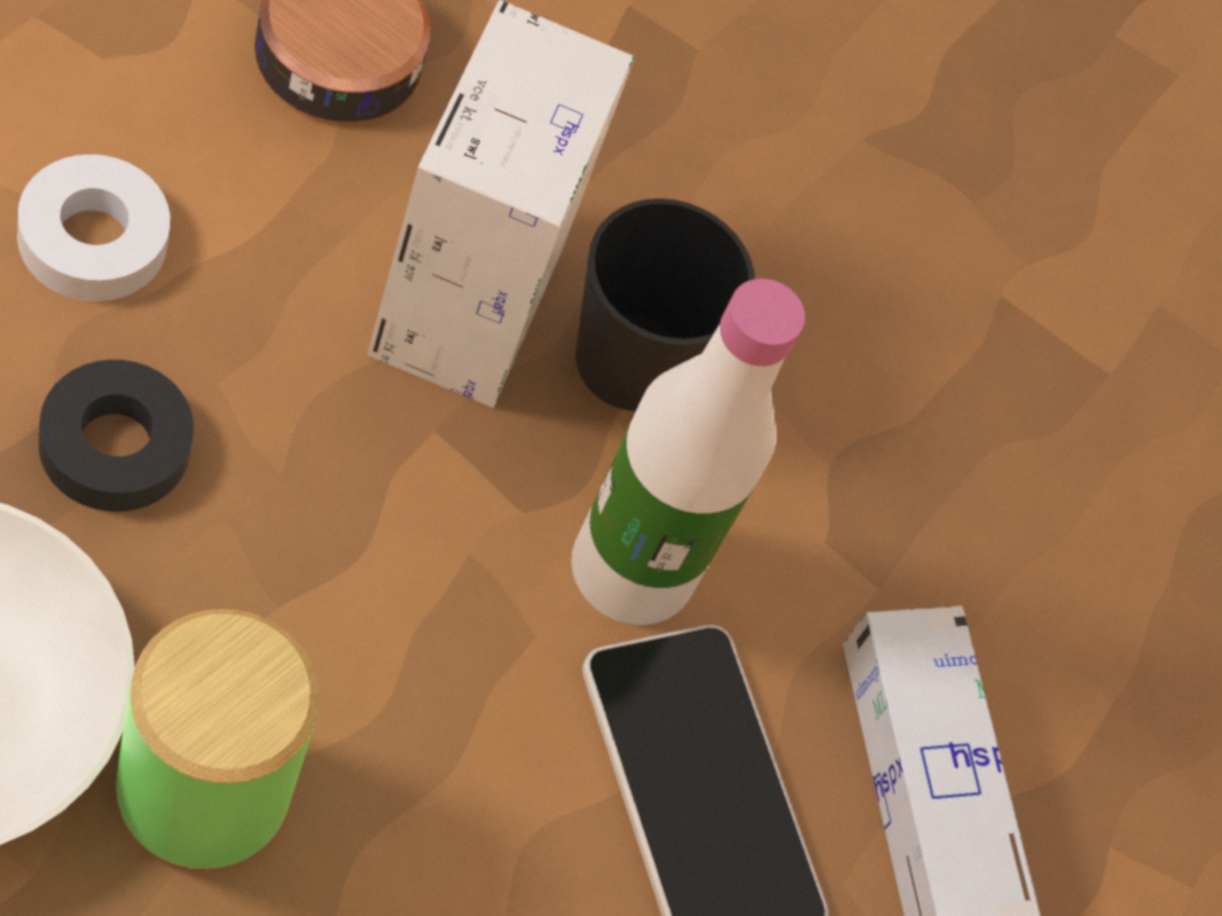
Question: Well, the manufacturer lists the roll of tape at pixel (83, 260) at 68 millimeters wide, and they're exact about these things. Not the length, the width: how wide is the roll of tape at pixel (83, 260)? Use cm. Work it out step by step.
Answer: Physical size = 6.8 cm (your figure)
No estimate is needed, so the answer is 6.8 cm.
